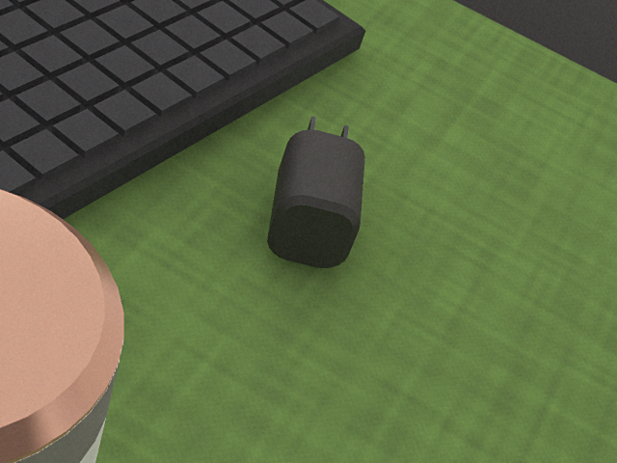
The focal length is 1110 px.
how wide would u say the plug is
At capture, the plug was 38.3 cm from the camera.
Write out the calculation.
Distance ≈ 38.3 cm (from the question)
Edge pixels: (275, 185), (362, 199)
Size in pixels = √((362 - 275)² + (199 - 185)²) = 88 px
Physical size = distance · size in pixels / focal length = 38.3 · 88 / 1110 = 3.0 cm
